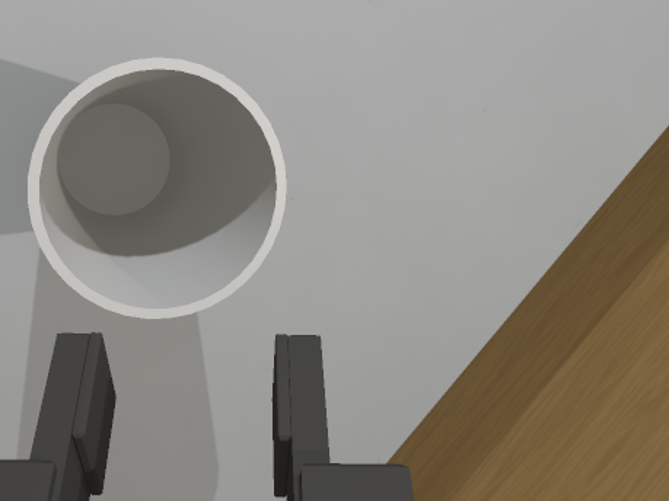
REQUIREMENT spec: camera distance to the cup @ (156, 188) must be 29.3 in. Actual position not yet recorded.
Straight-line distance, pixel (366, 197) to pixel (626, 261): 21.7 in.
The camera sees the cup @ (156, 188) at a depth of 12.2 in.
